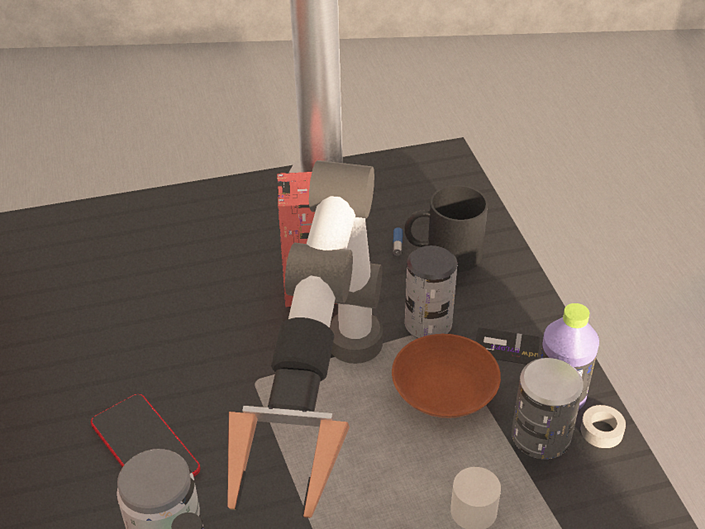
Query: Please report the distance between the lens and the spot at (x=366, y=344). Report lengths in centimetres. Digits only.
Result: 132.8
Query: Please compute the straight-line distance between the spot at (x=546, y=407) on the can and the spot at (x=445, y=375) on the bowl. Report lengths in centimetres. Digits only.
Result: 19.4
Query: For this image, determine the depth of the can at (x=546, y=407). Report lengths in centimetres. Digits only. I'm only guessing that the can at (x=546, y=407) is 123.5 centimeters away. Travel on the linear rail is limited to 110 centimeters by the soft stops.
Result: 116.3
